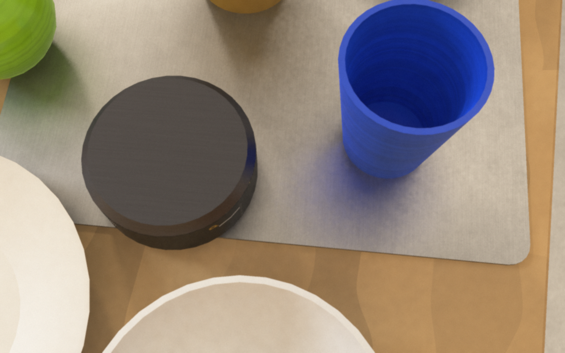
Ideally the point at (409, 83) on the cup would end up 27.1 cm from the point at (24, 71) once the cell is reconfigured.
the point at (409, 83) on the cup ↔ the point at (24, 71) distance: 20.7 cm.
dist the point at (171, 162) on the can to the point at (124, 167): 2.2 cm.
